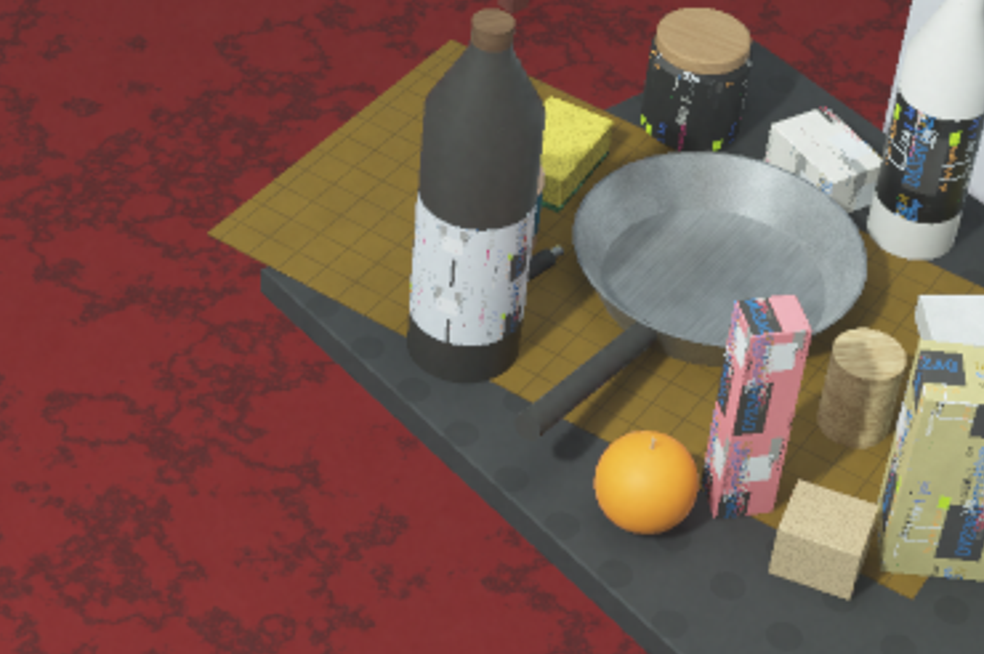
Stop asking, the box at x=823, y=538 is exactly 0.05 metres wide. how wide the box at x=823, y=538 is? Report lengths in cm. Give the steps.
True size ≈ 5.0 cm (given)
No estimate is needed, so the answer is 5.0 cm.
